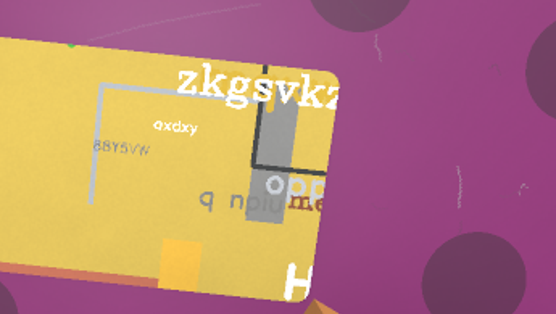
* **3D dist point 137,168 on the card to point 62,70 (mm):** 28
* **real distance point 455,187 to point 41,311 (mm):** 101
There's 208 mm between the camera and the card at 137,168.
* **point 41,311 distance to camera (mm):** 210
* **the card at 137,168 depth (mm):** 208
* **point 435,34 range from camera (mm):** 214
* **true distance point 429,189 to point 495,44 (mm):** 37
